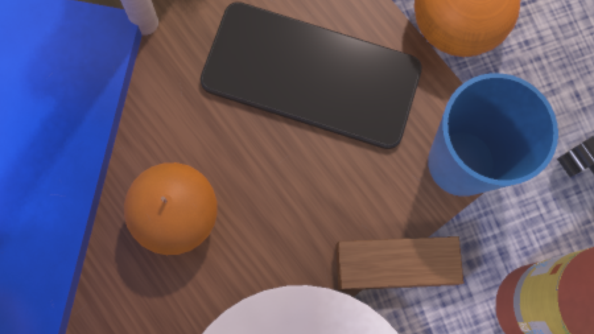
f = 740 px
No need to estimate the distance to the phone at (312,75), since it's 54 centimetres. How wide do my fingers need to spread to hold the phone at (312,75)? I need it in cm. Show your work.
Depth = 54.0 cm (as stated)
Edge pixels: (297, 120), (325, 29)
Span in pixels = sqrt((325 - 297)**2 + (120 - 29)**2) = 95 px
Real span = depth * span in pixels / focal length = 54.0 * 95 / 740 = 6.9 cm
